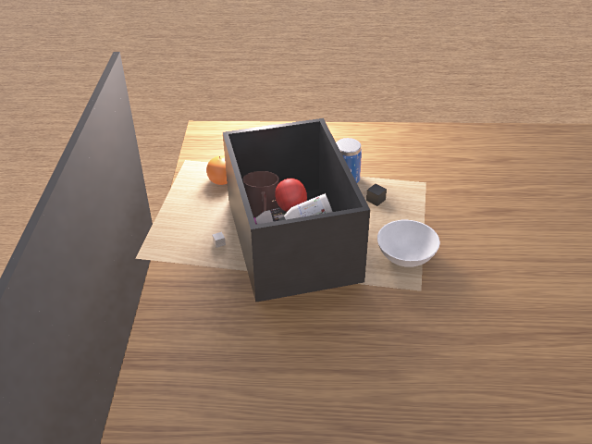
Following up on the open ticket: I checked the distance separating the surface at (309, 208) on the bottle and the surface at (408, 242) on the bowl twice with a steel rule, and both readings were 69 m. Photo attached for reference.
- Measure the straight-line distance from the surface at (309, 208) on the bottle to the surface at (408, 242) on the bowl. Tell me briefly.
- I think there's been a mix-up: it looks like 0.33 m, not 69 m.
